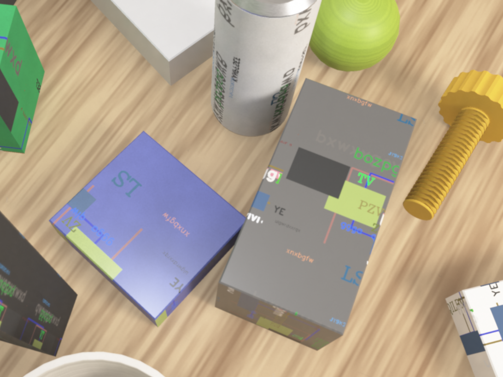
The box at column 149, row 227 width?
Approx. 8.8 cm
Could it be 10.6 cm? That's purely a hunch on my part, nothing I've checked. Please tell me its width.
Approx. 8.8 cm
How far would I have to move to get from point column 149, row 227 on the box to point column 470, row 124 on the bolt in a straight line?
Approx. 20.5 cm
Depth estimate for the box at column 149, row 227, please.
Approx. 35.2 cm
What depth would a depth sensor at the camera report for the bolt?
Approx. 37.4 cm
